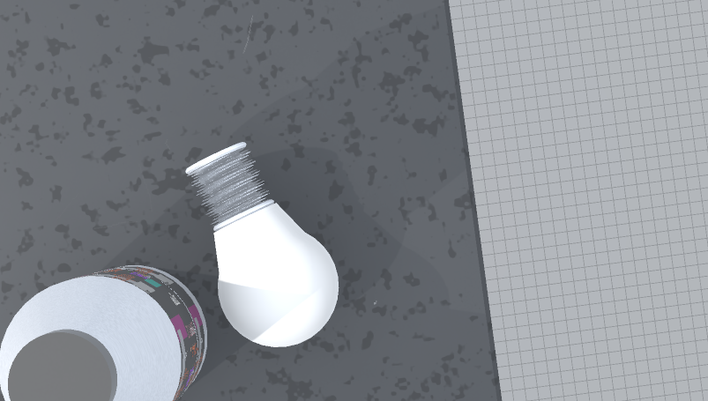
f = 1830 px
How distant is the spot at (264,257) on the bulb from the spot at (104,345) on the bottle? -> 128 mm.
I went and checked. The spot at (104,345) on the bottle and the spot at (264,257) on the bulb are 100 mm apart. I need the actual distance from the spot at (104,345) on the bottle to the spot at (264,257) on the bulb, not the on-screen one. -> 100 mm.
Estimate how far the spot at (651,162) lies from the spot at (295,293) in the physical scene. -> 681 mm.
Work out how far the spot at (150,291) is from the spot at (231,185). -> 61 mm.
